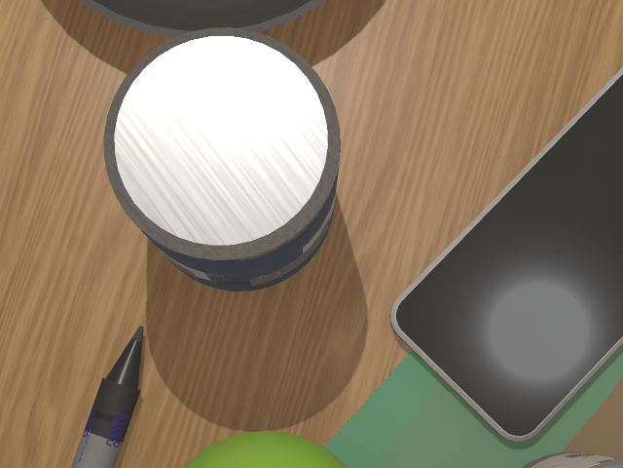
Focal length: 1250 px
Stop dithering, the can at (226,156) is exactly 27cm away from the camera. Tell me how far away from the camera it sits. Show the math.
Depth: about 27.0 cm (from the question)
There's nothing to calculate: the depth is 27.0 cm.
